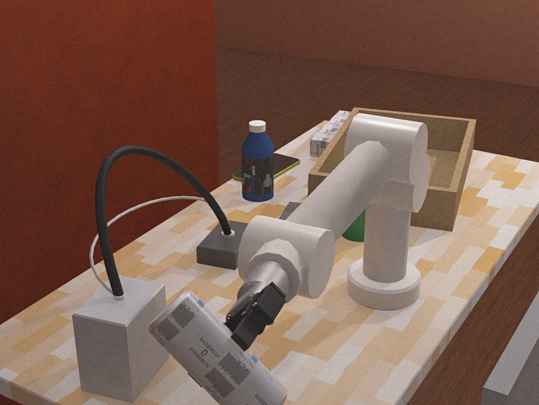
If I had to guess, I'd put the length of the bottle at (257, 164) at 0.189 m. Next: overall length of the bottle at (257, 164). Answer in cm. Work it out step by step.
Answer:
Distance from the camera ≈ 150.3 cm
Endpoints: (257, 120), (257, 201)
Apparent span = 201 - 120 = 81 px
Focal length ≈ 820 px
Actual span = distance from the camera * apparent span / focal length = 150.3 * 81 / 820 = 14.8 cm
